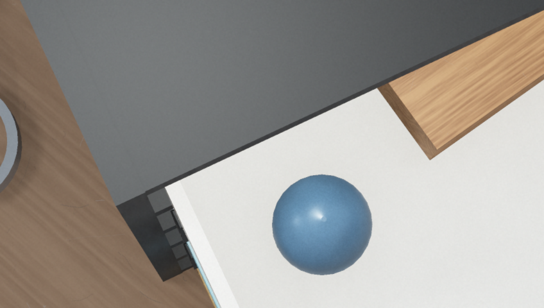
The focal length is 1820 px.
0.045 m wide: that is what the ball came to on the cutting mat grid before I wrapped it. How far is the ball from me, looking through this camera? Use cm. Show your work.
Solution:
Real span = 4.5 cm, as given
Opposite edges: (286, 189), (357, 259)
Apparent span = √((357 - 286)² + (259 - 189)²) = 100 px
Depth = focal length × real span / apparent span = 1820 × 4.5 / 100 = 81.9 cm
